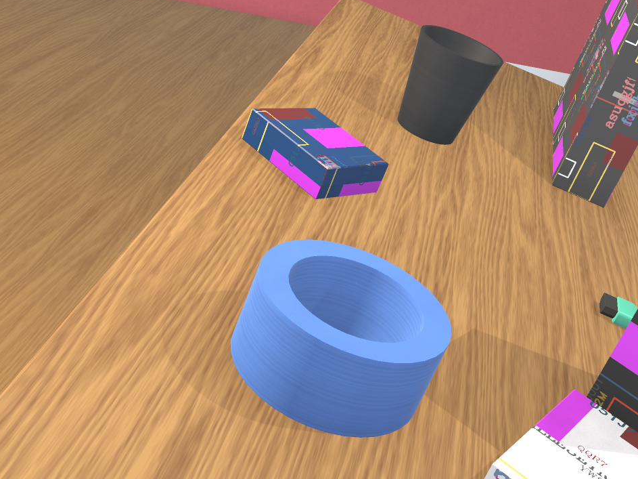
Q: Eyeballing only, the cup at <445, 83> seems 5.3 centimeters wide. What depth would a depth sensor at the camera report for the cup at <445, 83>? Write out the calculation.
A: Physical size ≈ 6.8 cm
Edges: (409, 72), (477, 102)
Size in pixels = √((477 - 409)² + (102 - 72)²) = 74 px
Focal length ≈ 990 px
Distance = focal length · physical size / size in pixels = 990 · 6.8 / 74 = 91.0 cm
